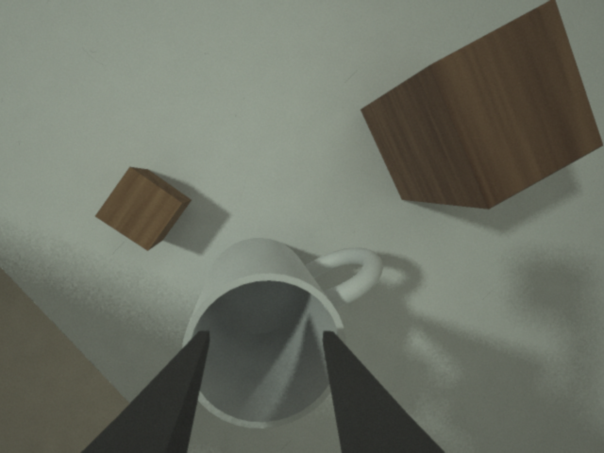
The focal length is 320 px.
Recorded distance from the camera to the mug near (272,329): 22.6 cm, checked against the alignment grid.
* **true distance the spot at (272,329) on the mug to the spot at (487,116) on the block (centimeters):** 17.6
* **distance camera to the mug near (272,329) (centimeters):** 22.6
